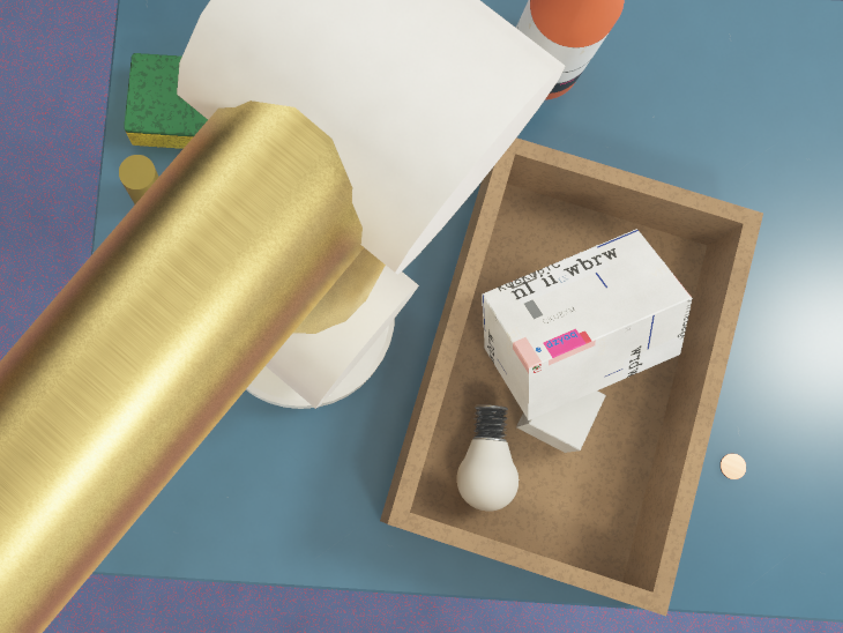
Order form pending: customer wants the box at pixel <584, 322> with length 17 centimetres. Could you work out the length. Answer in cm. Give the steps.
Distance from the camera ≈ 75.8 cm
Edge pixels: (493, 362), (678, 281)
Size in the image = √((678 − 493)² + (362 − 281)²) = 202 px
Focal length ≈ 1070 px
Real size = distance from the camera × size in the image / focal length = 75.8 × 202 / 1070 = 14.3 cm
